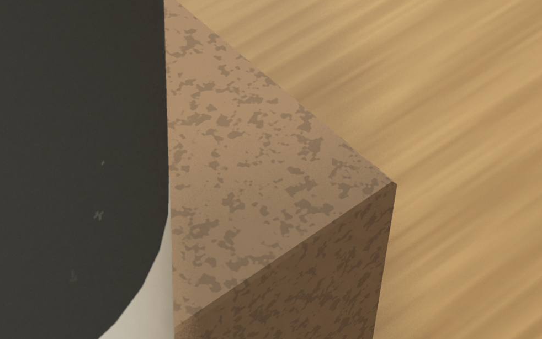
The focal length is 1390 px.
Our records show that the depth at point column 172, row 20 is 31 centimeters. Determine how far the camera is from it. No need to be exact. From what you told me, 31 centimeters.
